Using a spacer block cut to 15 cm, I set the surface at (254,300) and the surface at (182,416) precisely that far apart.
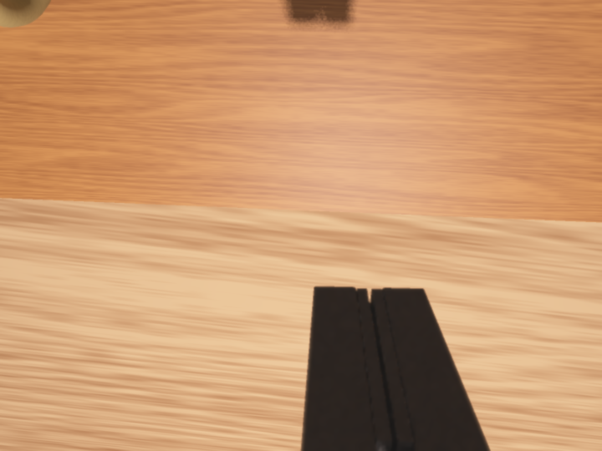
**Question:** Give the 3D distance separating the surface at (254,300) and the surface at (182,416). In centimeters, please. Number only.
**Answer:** 15

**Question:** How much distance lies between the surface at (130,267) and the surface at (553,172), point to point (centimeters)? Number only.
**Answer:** 28.5

